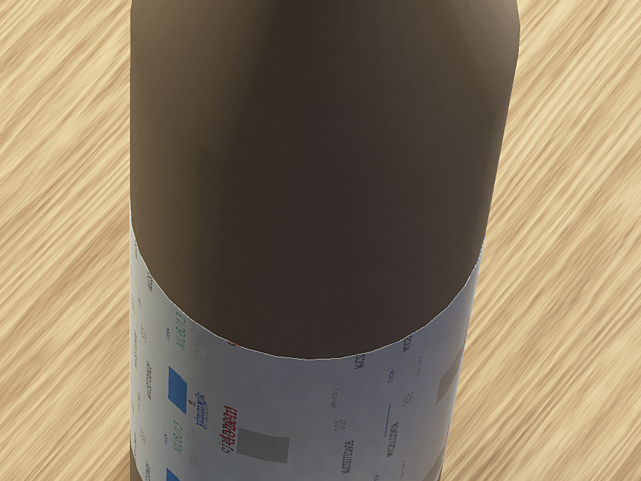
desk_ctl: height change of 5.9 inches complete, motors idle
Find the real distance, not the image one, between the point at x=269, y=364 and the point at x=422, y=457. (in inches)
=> 3.4
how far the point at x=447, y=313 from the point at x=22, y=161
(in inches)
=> 9.2
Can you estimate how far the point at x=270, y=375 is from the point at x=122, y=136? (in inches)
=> 8.8
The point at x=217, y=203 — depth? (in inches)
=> 27.6
